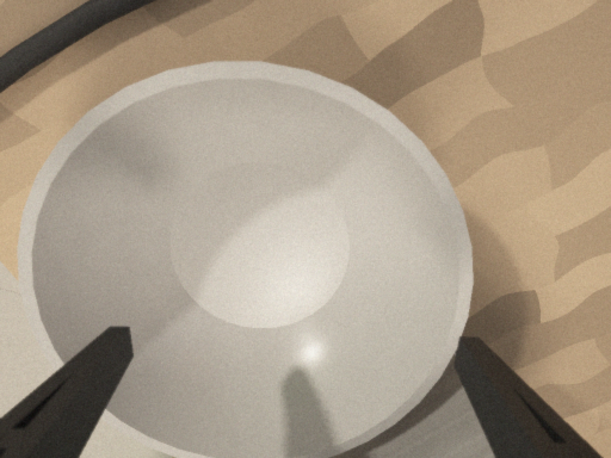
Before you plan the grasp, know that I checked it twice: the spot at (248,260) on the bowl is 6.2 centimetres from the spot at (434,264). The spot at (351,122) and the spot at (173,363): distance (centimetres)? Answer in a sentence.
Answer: The 3D distance between the spot at (351,122) and the spot at (173,363) comes to 9.9 centimetres.
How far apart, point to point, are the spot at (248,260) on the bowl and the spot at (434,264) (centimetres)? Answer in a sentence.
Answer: From the spot at (248,260) on the bowl to the spot at (434,264) it is 6.2 centimetres.
